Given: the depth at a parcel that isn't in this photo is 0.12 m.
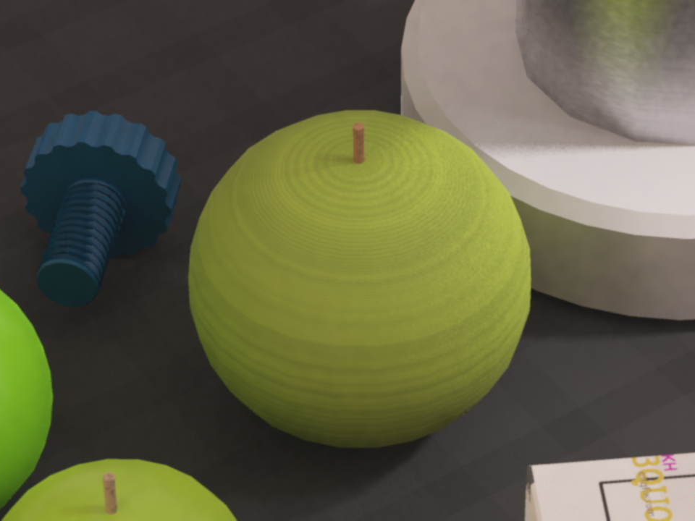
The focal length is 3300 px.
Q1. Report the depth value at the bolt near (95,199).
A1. 0.81 m

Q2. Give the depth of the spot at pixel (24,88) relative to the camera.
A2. 0.882 m

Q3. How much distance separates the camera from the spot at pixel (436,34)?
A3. 0.842 m

